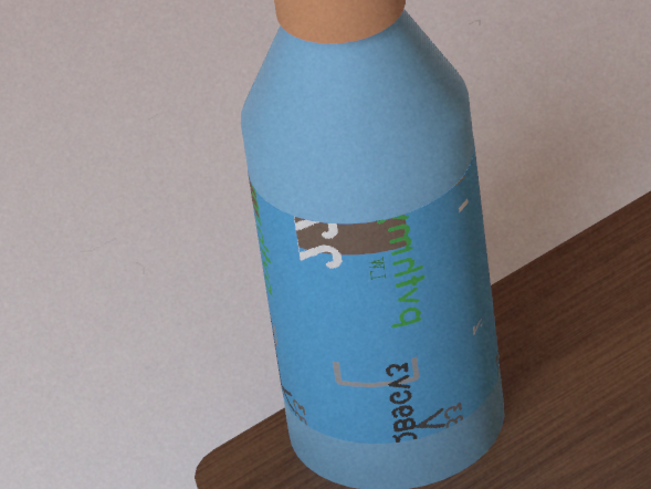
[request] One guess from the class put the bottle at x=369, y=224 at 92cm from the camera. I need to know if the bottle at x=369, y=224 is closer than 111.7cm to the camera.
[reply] yep
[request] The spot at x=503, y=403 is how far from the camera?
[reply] 99.1cm
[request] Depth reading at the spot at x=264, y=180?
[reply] 93cm
